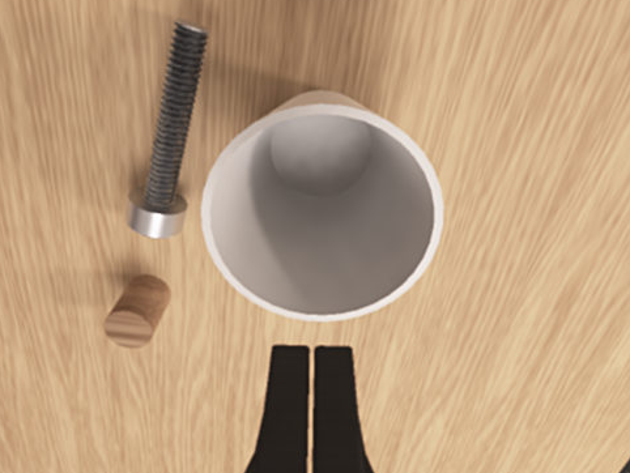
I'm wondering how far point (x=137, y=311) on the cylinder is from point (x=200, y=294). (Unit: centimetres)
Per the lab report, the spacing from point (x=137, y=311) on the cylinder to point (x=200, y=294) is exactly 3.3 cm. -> It comes to 3.3 cm.
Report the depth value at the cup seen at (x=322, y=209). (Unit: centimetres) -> 17.3 cm from the camera.
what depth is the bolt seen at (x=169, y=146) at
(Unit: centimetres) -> Depth: 15.9 cm.
